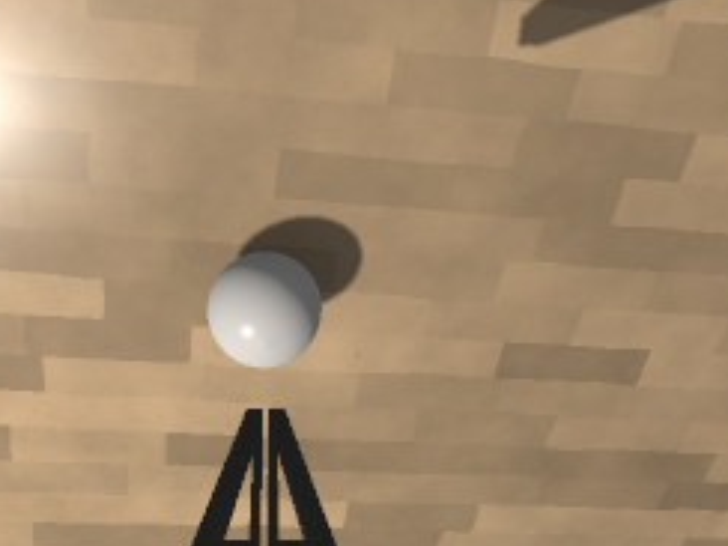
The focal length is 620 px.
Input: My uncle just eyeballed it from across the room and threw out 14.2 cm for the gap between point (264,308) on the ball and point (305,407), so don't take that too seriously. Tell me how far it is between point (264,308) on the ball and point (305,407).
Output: 9.4 cm.
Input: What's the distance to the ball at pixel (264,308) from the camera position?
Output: 21.6 cm.
